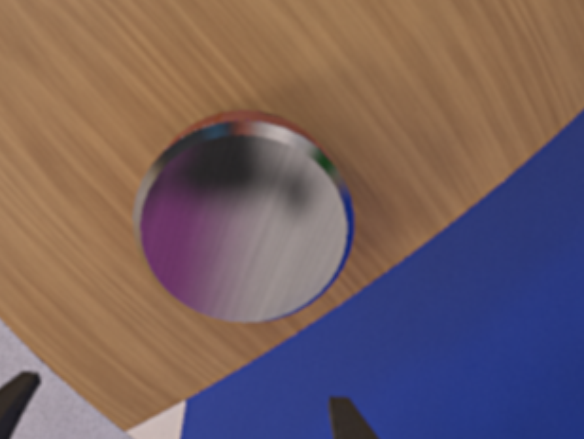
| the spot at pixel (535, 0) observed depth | 6 inches. |
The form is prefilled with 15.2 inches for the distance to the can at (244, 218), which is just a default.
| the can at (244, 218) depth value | 5.7 inches. |
